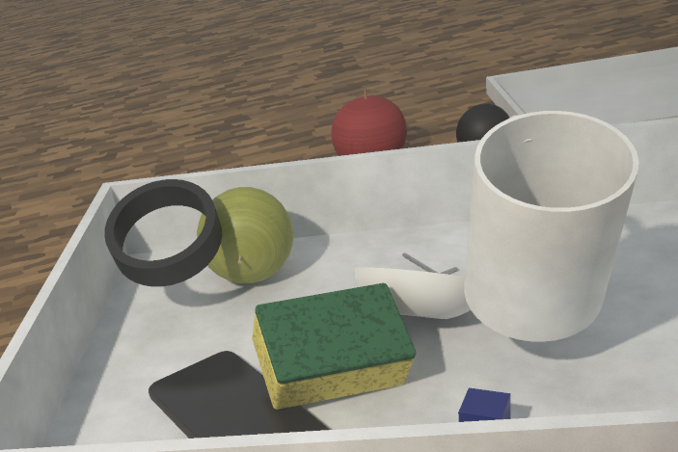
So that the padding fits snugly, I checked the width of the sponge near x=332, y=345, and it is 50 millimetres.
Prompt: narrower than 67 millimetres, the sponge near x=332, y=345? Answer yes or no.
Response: yes

